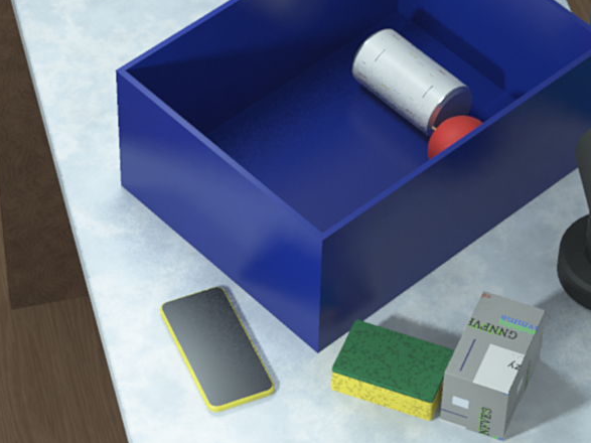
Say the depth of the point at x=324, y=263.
roughly 2.57 m
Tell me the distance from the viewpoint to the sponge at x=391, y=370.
roughly 2.61 m
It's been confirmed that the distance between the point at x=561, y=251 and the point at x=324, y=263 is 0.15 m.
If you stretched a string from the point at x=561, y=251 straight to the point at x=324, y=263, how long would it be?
0.15 m
